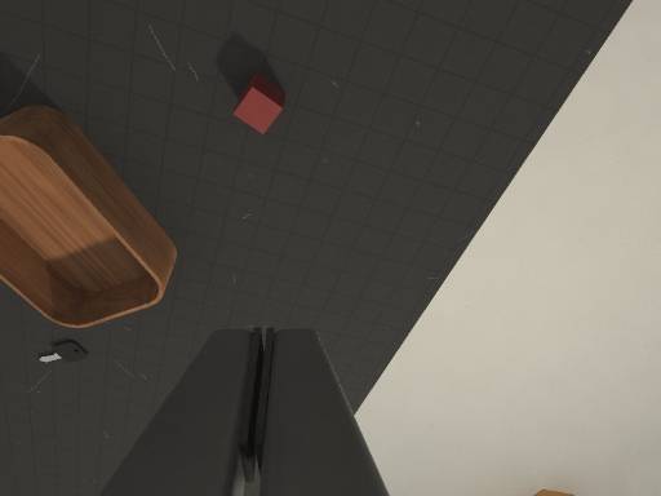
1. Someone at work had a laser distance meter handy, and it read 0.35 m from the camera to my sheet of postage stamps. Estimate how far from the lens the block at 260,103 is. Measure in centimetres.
28 centimetres
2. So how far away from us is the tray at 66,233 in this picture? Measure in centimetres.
36.2 centimetres
